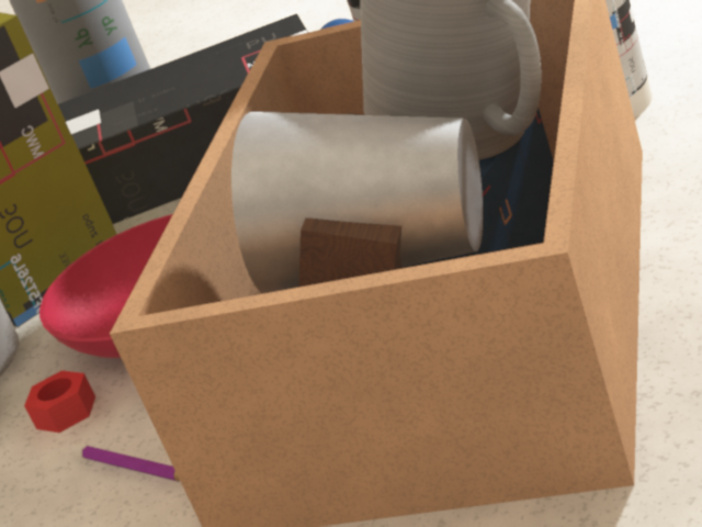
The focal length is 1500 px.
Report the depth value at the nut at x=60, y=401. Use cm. 81.7 centimeters
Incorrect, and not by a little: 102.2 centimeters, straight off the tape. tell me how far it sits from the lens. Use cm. 102.2 centimeters
